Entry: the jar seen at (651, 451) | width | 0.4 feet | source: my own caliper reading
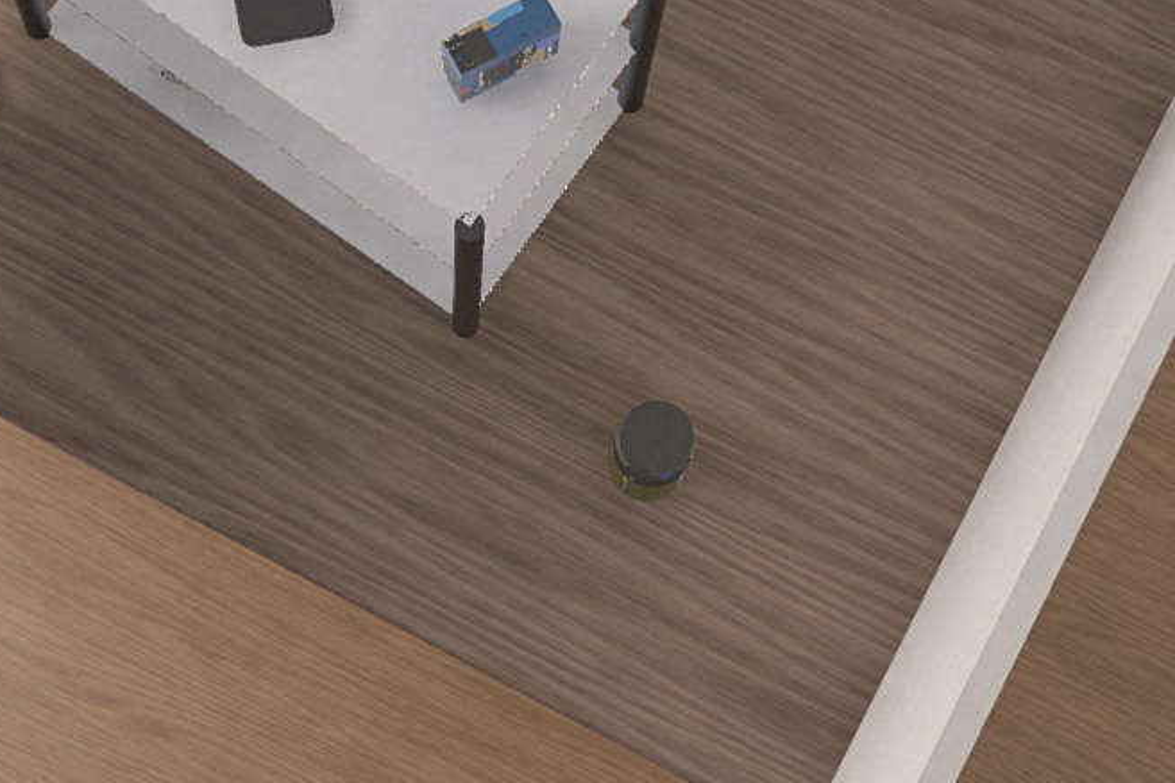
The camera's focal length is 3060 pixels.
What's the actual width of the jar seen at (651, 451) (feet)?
0.4
